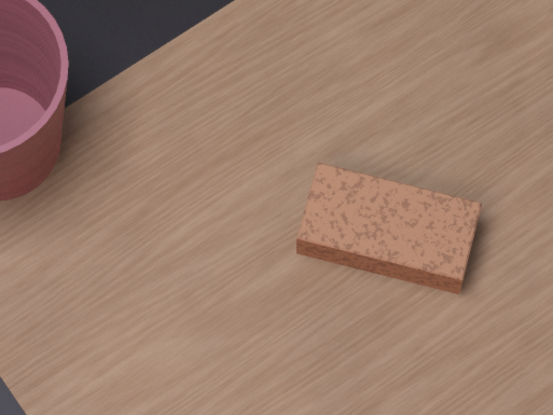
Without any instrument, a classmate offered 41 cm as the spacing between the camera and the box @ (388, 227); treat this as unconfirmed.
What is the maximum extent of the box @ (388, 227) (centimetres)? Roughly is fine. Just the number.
7
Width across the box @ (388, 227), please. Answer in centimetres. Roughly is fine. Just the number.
4
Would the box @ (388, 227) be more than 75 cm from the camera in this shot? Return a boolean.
True
